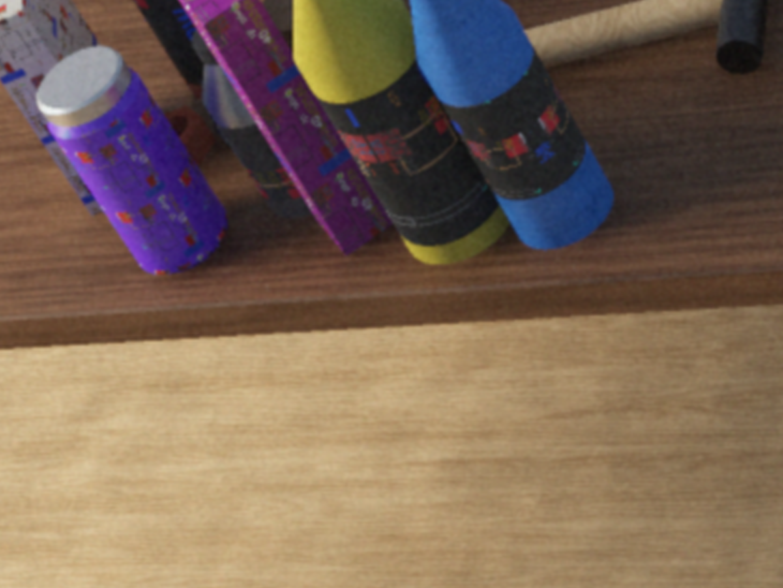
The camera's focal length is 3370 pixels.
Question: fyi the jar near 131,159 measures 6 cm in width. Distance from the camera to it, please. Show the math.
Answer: True span ≈ 6.0 cm (given)
Edges: (91, 188), (175, 132)
Apparent span = sqrt((175 - 91)^2 + (188 - 132)^2) = 101 px
Distance from the camera = focal length * true span / apparent span = 3370 * 6.0 / 101 = 200.2 cm
